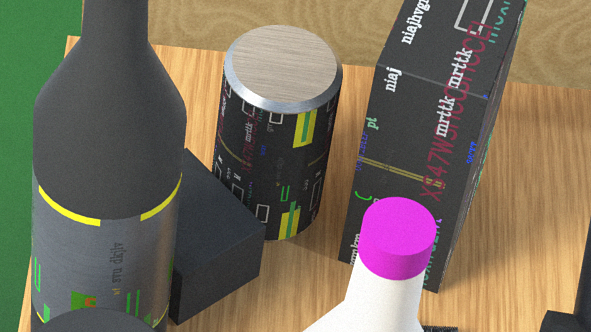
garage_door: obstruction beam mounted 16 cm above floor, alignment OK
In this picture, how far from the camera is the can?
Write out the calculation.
True span: about 6.4 cm
Edges: (217, 122), (330, 142)
Span in the image = sqrt((330 - 217)^2 + (142 - 122)^2) = 115 px
Focal length: about 2070 px
Distance = focal length * true span / span in the image = 2070 * 6.4 / 115 = 115.2 cm
